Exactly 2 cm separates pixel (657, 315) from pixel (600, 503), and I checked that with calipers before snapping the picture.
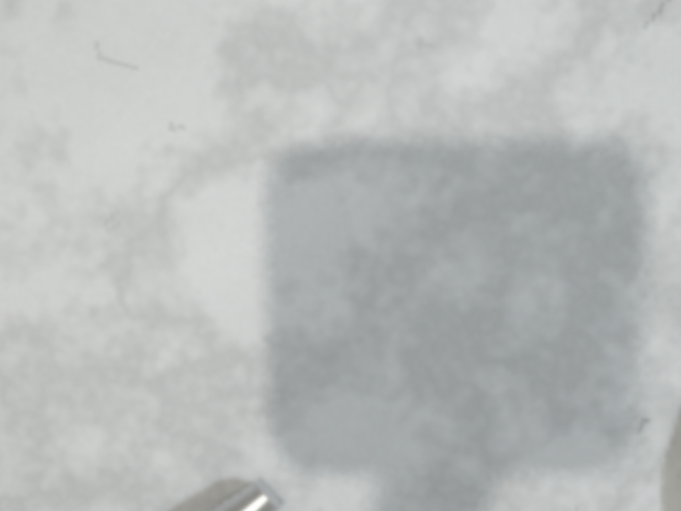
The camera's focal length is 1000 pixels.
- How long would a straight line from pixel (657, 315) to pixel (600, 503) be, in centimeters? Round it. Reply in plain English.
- Straight line: 2 cm.
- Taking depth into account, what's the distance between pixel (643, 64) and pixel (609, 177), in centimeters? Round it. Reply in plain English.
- 1 cm
